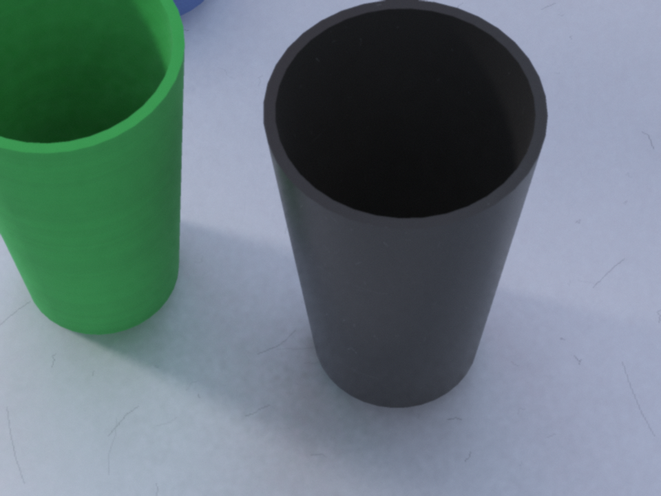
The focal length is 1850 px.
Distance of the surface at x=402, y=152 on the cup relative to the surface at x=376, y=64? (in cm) 3.7 cm.
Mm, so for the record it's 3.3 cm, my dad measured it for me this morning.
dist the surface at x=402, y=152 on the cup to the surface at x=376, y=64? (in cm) 3.3 cm.
